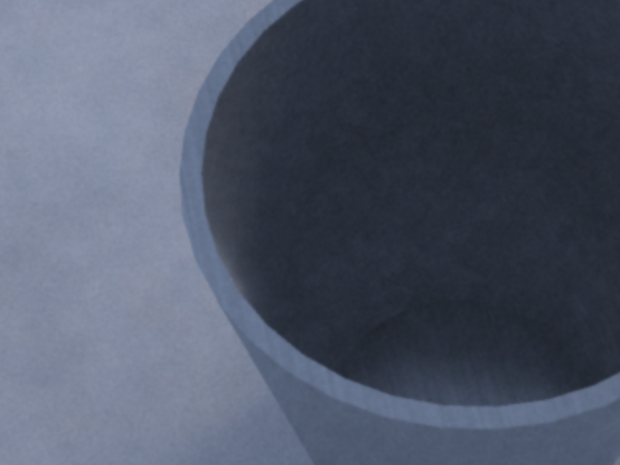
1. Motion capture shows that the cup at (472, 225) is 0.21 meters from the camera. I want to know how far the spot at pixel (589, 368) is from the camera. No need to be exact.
0.21 meters.
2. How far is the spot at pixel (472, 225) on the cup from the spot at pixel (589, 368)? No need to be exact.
0.03 meters.
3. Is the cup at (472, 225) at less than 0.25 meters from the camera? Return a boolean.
True
